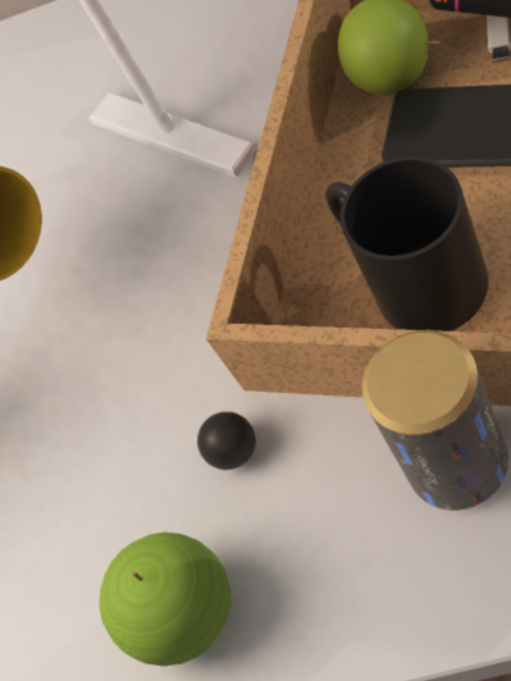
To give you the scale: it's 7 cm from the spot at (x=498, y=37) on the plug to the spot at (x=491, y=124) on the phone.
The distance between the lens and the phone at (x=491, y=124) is 74 cm.
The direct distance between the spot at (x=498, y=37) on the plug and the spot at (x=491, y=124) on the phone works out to 7 cm.
